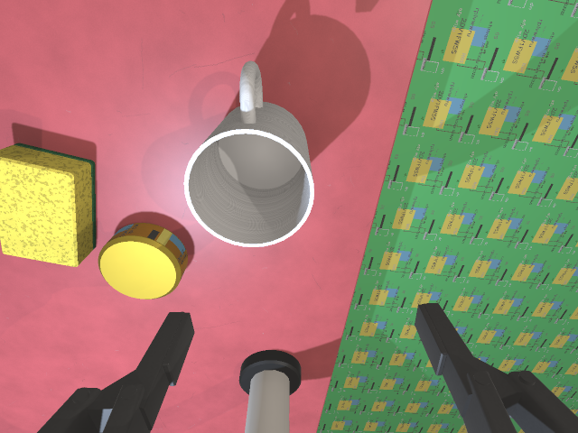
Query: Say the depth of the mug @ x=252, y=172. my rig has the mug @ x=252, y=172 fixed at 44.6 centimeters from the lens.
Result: Using the given value, 44.6 centimeters.
